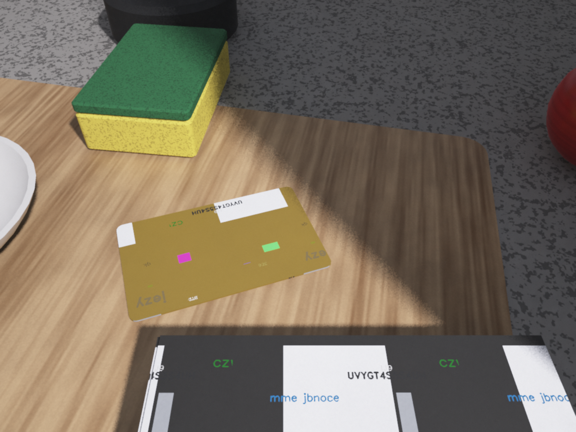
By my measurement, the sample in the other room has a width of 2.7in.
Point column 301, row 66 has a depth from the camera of 12.9in.
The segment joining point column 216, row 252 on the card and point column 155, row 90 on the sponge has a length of 3.8in.
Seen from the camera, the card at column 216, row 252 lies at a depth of 8.2in.
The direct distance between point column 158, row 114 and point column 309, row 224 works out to 3.7in.
